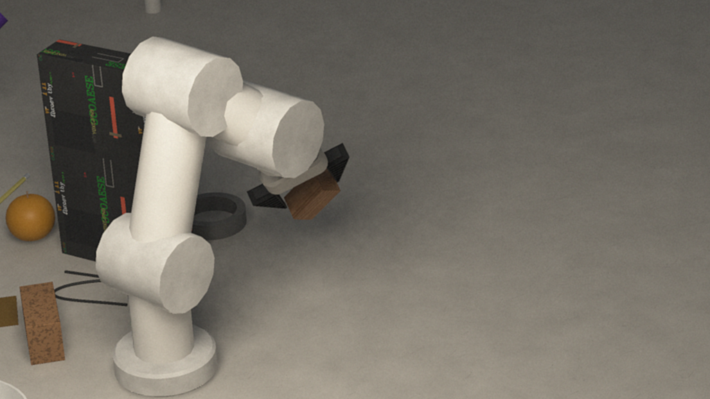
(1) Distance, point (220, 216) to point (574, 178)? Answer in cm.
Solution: 53 centimetres
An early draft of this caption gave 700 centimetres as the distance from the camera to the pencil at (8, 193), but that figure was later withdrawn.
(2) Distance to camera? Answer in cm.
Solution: 327 centimetres
